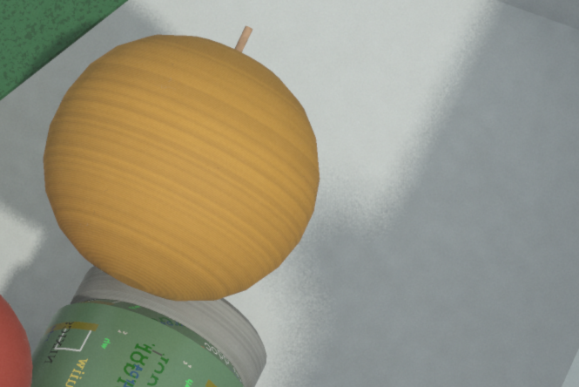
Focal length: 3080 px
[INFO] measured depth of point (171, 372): 93cm.
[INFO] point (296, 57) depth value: 107cm.
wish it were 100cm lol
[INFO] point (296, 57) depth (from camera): 107cm.
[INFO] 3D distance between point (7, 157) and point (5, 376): 16.9cm.
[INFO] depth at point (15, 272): 102.9cm.
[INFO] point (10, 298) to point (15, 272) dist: 1cm.
